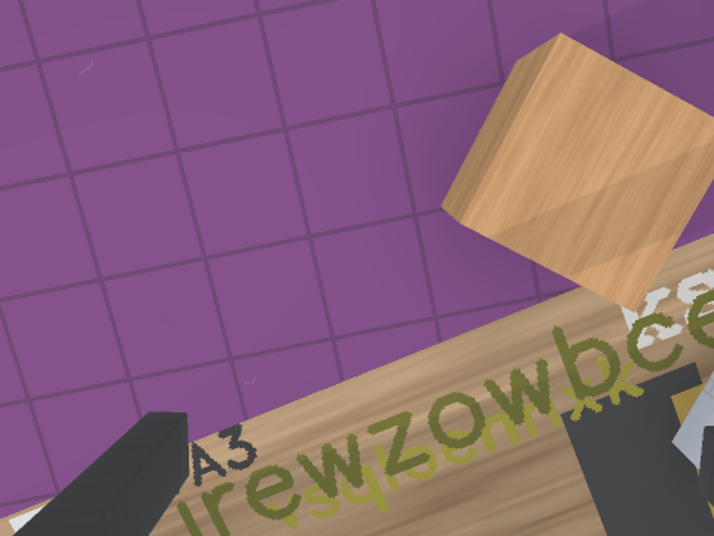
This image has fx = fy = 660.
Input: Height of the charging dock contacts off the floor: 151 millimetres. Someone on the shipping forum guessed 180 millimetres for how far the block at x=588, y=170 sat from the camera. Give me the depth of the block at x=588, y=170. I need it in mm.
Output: 169 millimetres
